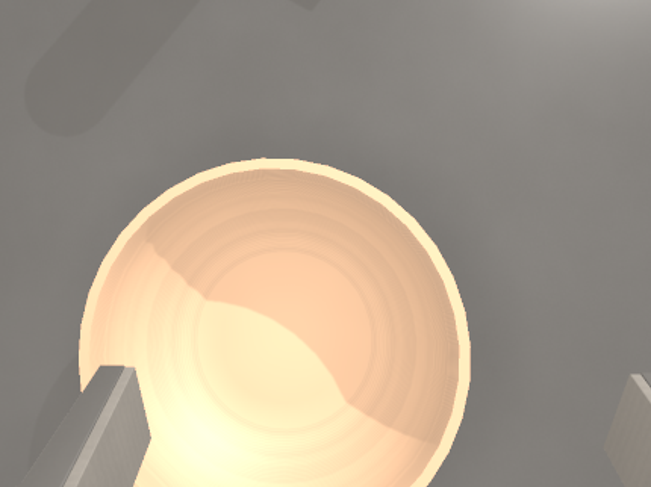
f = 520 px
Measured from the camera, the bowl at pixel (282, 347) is 18 centimetres away.
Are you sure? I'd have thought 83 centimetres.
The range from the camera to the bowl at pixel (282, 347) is 18 centimetres.
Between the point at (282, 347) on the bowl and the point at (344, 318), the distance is 2 centimetres.
